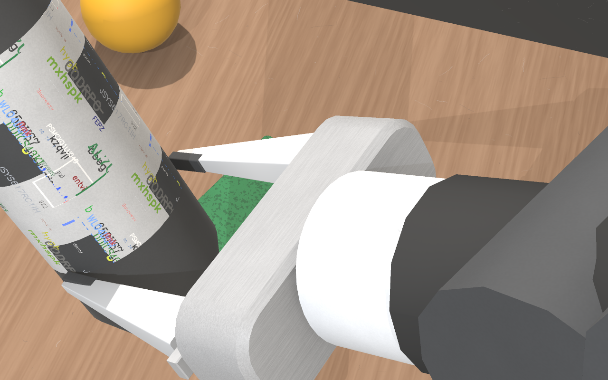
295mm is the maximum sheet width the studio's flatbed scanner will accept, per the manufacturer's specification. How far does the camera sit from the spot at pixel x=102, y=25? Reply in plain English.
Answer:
The camera is 810mm from the spot at pixel x=102, y=25.
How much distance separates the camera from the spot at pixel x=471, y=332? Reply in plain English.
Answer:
Around 300mm.
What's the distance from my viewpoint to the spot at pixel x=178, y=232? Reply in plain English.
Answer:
I'd say 486mm.
